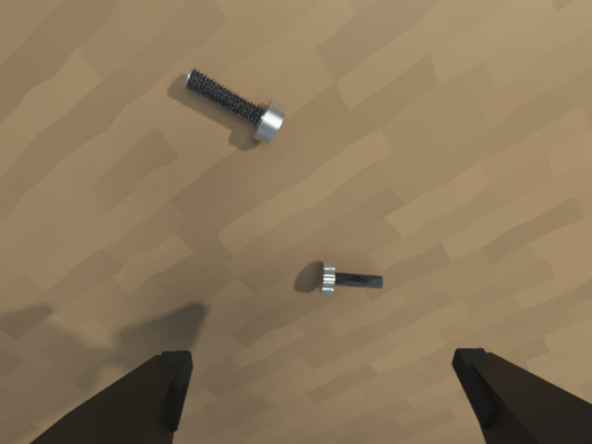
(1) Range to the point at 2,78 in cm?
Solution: 18.4 cm
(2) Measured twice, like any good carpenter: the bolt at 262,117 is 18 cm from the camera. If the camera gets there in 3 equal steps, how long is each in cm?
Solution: 6 cm
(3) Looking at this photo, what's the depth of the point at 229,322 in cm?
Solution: 25.4 cm
